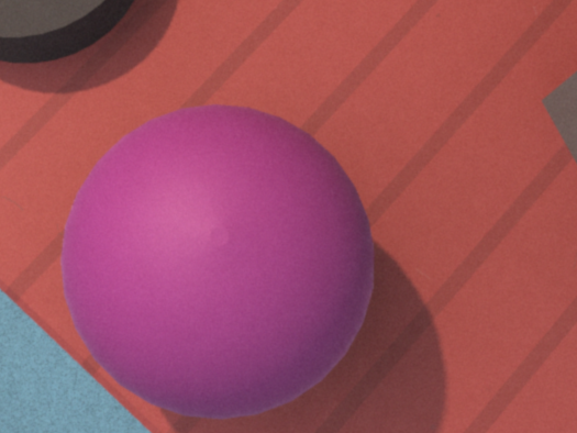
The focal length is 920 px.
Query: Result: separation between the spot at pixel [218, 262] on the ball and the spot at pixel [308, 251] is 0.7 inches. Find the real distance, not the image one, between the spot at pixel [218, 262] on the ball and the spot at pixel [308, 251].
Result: 0.7 inches
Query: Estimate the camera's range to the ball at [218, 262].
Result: 6.7 inches
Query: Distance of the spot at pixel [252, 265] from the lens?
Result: 6.7 inches
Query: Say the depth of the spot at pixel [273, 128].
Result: 7.4 inches
